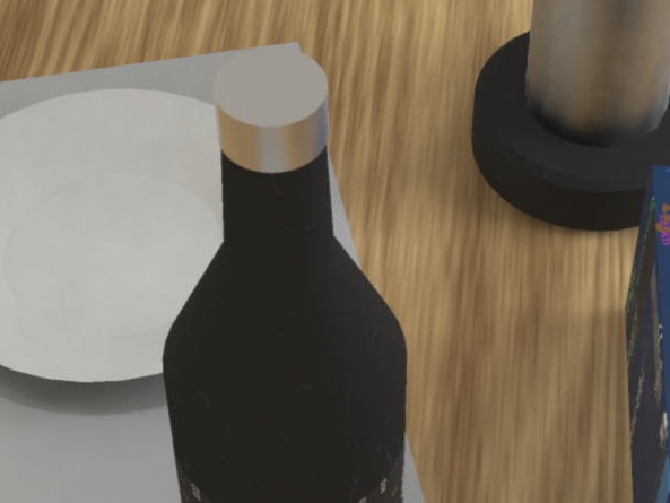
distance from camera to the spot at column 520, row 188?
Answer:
842 mm
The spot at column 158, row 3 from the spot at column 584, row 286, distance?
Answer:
282 mm
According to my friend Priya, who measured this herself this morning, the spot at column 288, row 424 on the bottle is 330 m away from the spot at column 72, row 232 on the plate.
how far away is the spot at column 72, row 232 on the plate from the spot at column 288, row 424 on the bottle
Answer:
Roughly 332 mm. The 330 m figure must have the wrong number or unit.
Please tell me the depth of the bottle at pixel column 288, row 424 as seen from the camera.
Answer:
536 mm
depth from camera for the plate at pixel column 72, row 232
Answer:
845 mm
